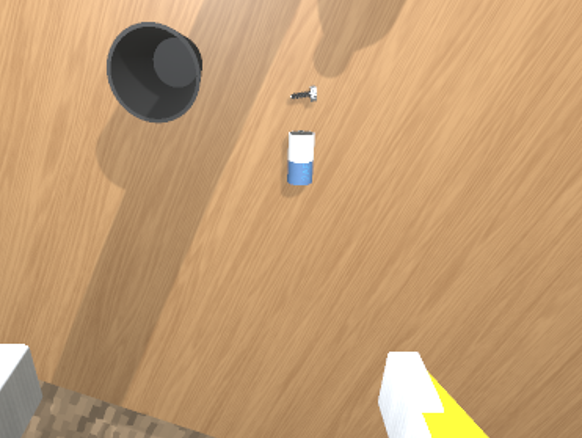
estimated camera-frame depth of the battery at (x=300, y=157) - 47 centimeters
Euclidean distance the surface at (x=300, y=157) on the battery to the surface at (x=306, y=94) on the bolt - 6 centimeters
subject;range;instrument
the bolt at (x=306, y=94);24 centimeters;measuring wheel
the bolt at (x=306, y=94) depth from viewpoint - 24 centimeters
